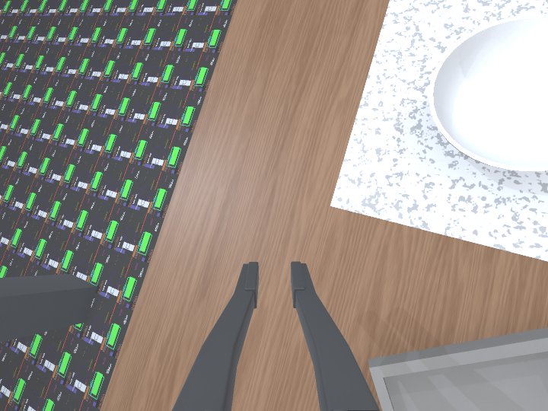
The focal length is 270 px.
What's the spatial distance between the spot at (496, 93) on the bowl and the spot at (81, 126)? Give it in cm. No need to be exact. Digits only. 196
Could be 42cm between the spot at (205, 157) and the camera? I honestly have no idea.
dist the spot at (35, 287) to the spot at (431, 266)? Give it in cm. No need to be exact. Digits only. 149
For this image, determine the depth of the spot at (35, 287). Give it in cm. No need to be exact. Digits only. 113
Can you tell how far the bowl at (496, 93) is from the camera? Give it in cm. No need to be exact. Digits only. 21
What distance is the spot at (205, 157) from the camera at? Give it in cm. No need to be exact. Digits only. 28
